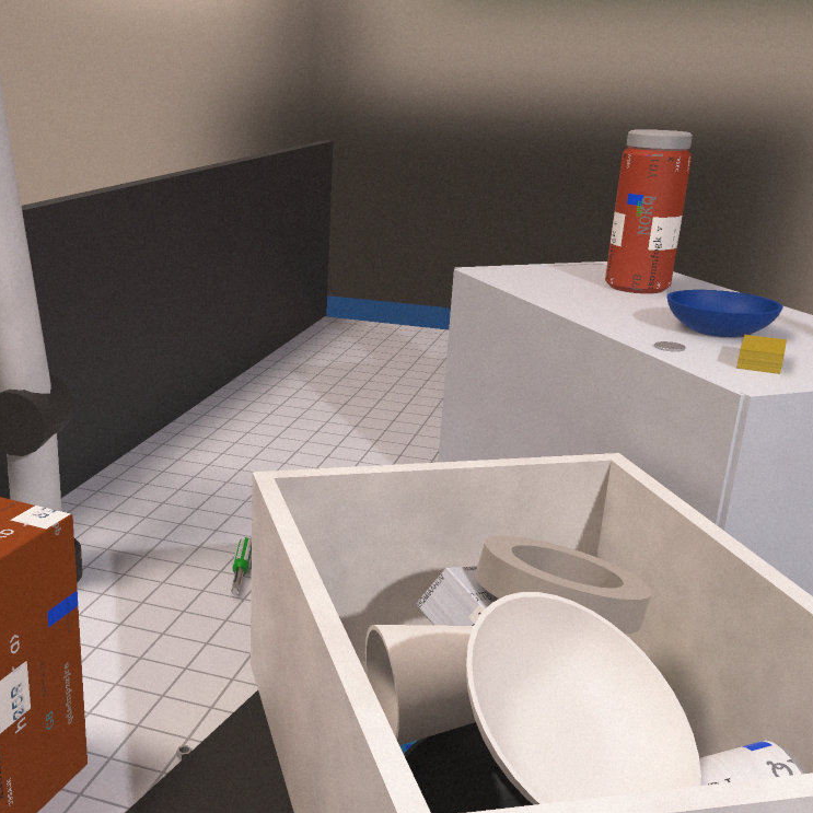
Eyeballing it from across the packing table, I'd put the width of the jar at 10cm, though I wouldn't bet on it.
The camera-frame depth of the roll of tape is 73.4cm.
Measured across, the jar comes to 6.1cm.
